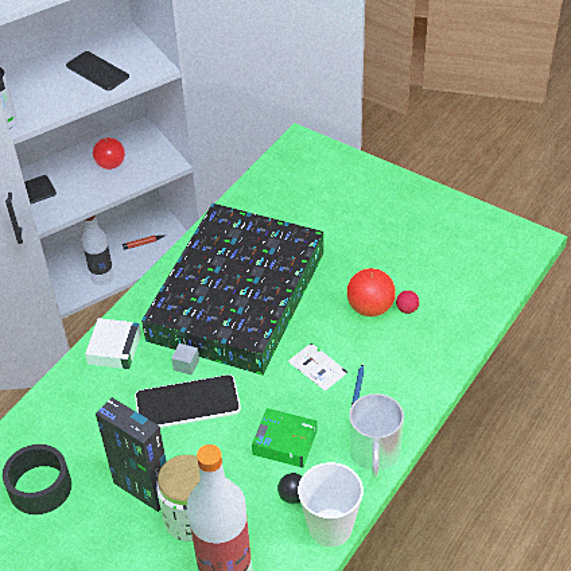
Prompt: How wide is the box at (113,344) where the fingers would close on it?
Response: ~0.08 metres

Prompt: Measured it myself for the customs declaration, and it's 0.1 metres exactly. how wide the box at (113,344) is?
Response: 0.1 metres

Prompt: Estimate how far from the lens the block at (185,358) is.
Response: ~2.46 metres

